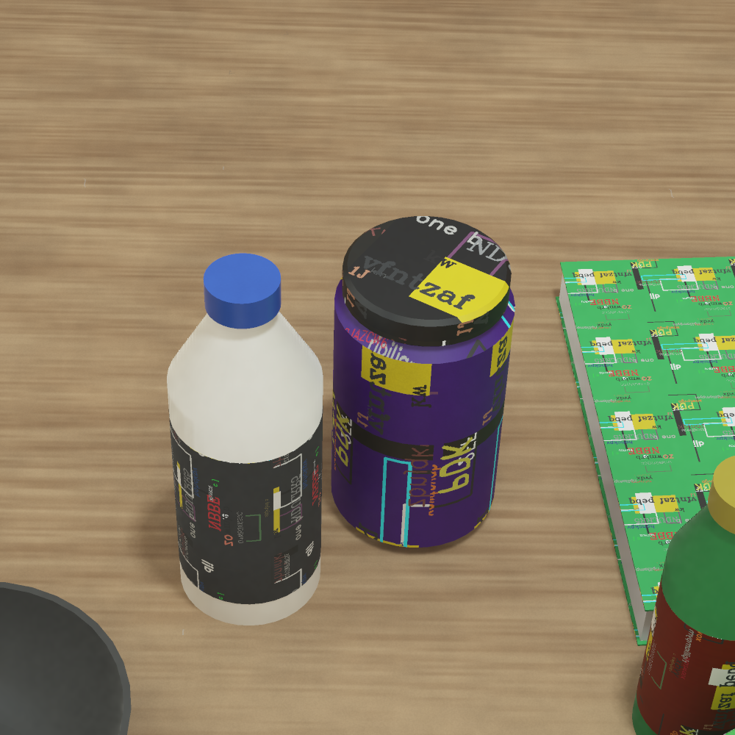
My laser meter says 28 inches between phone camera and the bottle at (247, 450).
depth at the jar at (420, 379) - 29.2 inches
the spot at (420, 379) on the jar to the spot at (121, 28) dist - 18.9 inches
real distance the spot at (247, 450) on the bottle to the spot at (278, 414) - 0.8 inches
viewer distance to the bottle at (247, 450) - 28 inches
